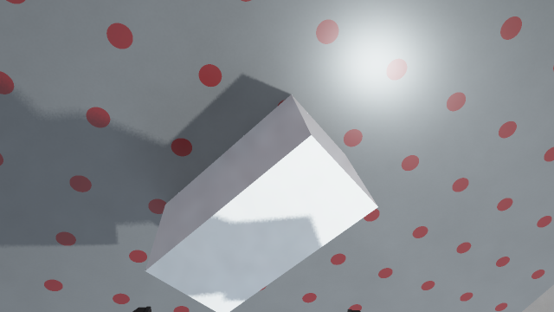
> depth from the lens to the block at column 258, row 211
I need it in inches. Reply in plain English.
It's about 4.4 inches away.
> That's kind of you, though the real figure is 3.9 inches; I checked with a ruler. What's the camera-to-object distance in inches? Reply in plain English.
3.9 inches.
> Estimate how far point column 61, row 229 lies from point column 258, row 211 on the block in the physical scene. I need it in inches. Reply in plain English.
3.7 inches
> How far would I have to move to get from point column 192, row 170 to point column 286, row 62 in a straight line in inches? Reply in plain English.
Straight line: 2.2 inches.
